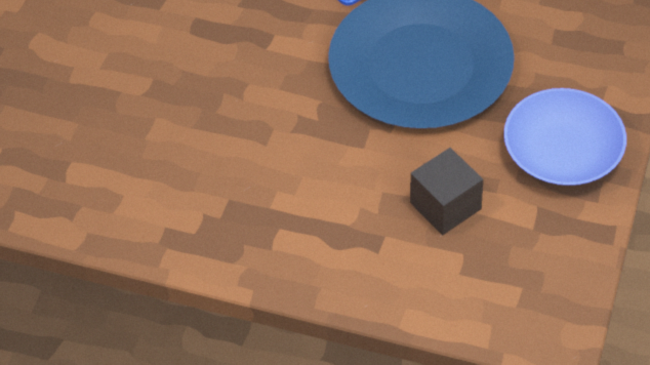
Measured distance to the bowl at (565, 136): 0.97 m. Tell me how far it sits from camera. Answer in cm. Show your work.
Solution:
Depth = 97.0 cm (given)
So the depth is 97.0 cm.
